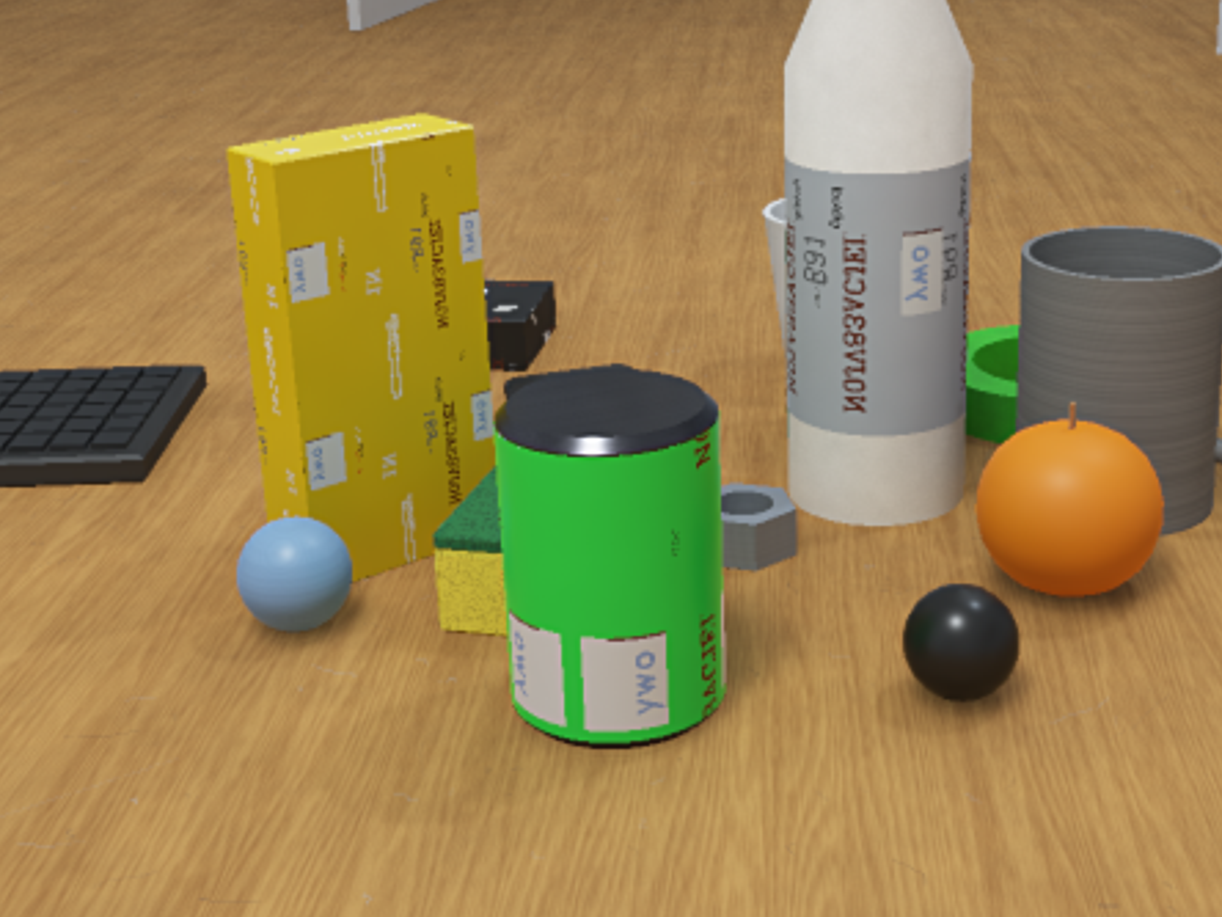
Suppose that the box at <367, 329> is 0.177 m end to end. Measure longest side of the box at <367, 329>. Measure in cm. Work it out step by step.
Real span ≈ 17.7 cm (your figure)
No estimate is needed, so the answer is 17.7 cm.
